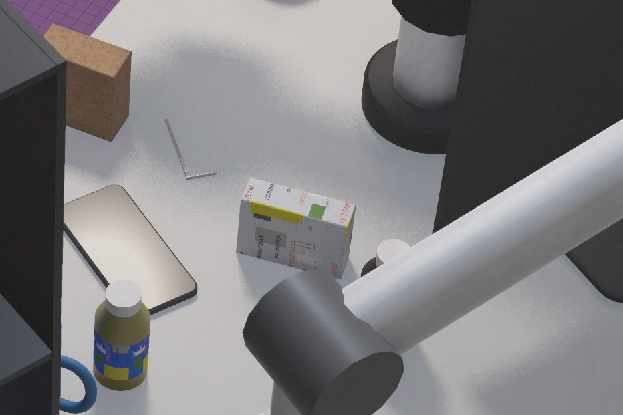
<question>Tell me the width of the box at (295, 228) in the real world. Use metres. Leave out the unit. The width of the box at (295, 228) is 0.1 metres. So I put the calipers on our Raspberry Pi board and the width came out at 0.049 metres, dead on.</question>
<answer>0.1</answer>
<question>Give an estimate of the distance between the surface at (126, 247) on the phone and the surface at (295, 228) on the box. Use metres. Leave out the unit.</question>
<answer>0.15</answer>
